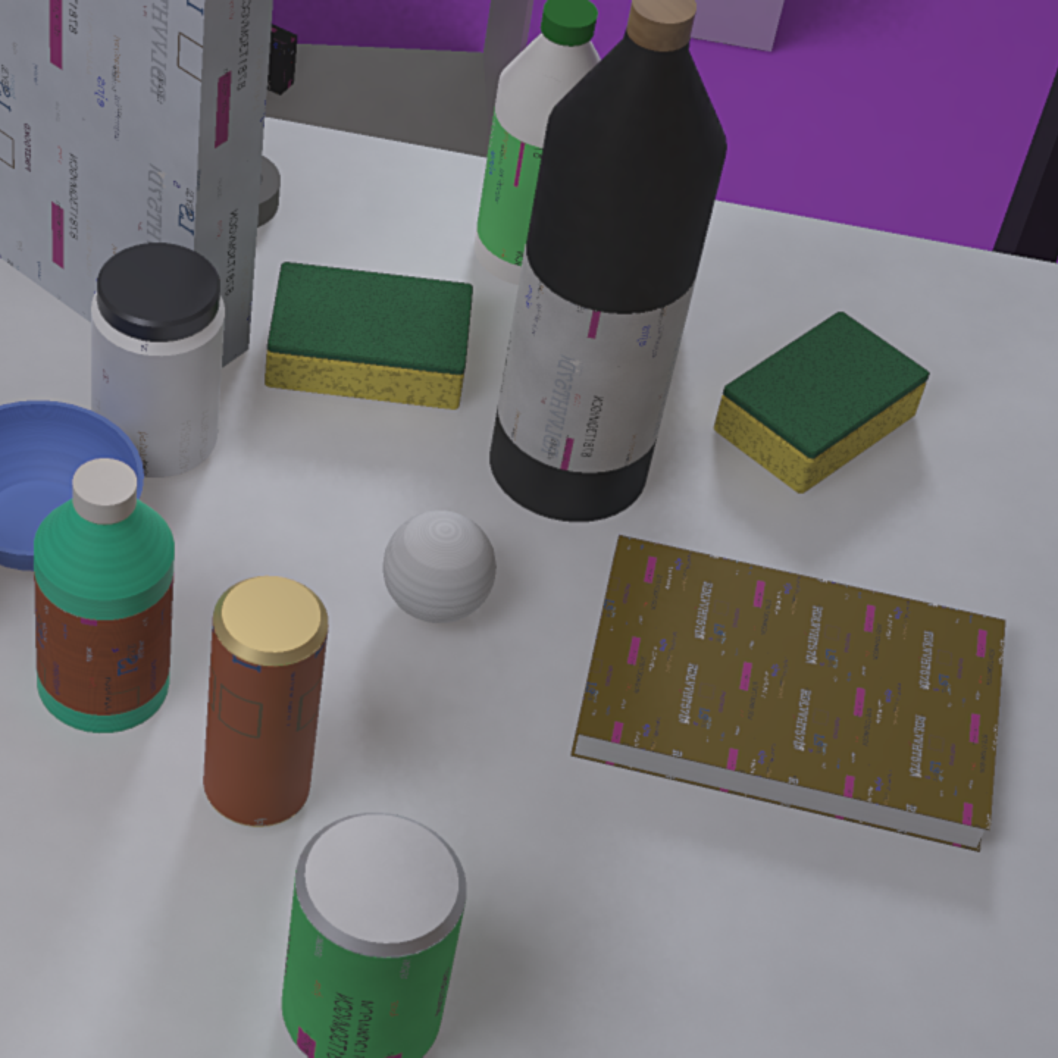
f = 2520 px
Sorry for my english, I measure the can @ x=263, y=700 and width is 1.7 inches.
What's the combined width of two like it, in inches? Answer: 3.4 inches
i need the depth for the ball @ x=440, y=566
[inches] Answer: 43.1 inches
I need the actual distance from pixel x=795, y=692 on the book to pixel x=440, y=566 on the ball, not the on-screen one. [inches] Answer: 6.4 inches
